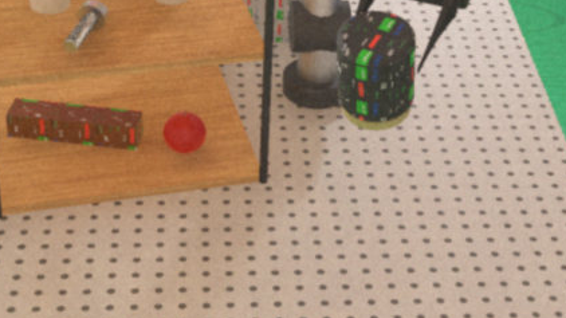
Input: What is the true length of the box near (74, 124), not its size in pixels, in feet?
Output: 0.6
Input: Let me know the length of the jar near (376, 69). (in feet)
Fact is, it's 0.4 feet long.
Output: 0.4
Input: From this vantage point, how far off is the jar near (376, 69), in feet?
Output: 4.1
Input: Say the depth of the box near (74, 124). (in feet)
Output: 5.4
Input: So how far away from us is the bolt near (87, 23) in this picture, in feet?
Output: 5
